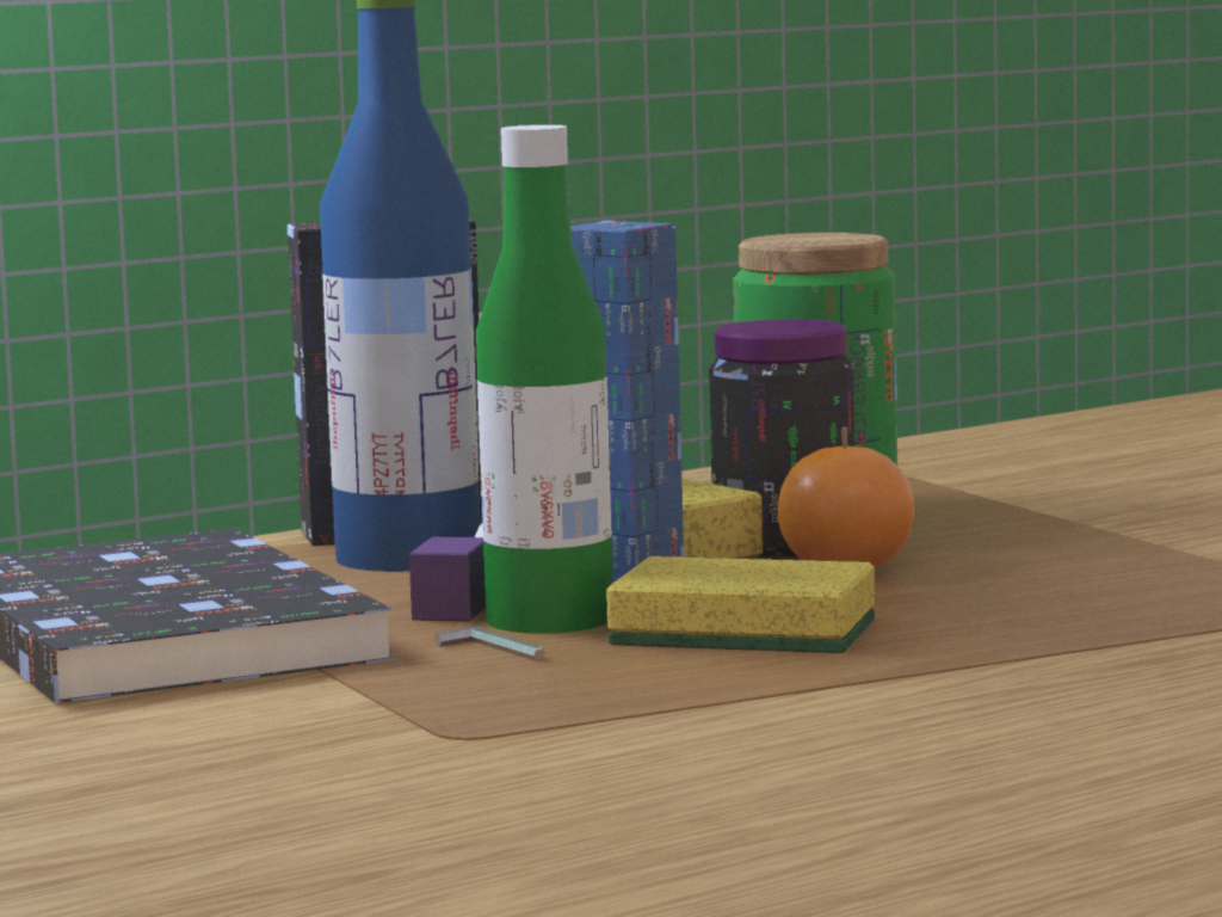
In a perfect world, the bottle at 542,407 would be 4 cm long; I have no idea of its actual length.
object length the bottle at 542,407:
23 cm
